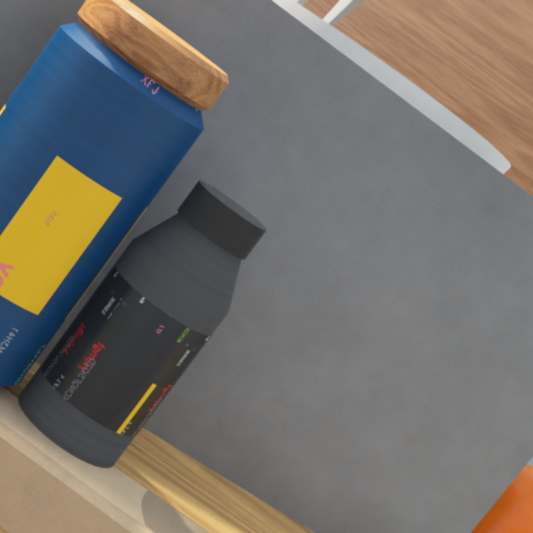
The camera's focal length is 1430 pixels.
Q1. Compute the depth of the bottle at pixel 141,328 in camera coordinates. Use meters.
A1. Around 0.495 m.

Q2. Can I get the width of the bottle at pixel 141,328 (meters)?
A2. Around 0.043 m.

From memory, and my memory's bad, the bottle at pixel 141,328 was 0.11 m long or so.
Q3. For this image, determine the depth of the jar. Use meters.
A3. Around 0.476 m.

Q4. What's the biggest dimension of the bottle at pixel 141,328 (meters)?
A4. Around 0.106 m.

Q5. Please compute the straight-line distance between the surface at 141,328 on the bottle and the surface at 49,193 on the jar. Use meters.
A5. Around 0.058 m.

